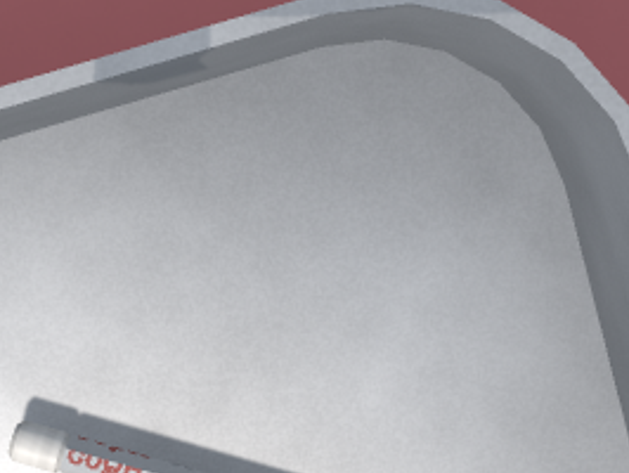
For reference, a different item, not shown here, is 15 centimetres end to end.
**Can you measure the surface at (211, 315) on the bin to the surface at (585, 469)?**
The distance is about 8 centimetres.

